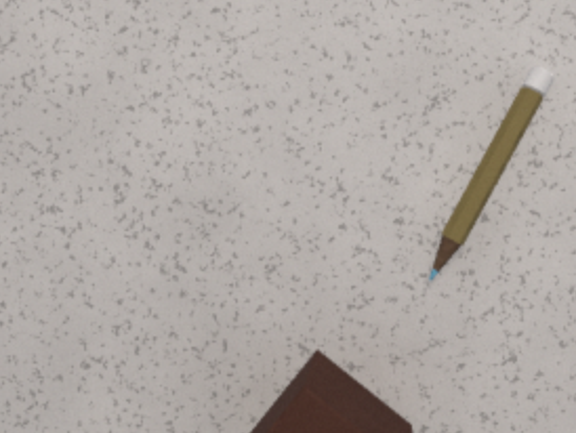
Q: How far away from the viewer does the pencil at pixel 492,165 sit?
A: 0.249 m
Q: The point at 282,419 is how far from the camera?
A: 0.222 m
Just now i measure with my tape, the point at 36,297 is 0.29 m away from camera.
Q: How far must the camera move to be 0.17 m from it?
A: 0.12 m
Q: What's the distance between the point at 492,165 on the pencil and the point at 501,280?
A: 0.051 m
